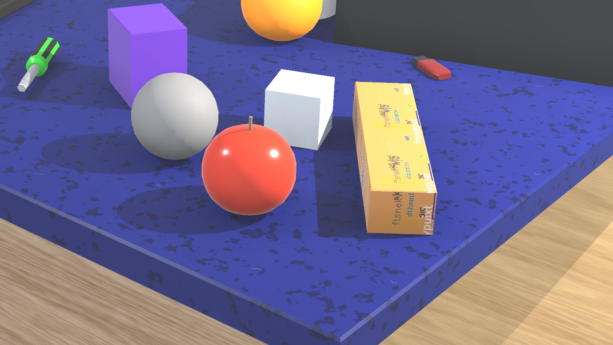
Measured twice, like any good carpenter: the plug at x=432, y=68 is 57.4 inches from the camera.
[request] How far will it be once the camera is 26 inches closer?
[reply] Going by the figure you gave, it's 31.4 inches.
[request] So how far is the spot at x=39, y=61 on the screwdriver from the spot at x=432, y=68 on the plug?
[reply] I get 17.5 inches.
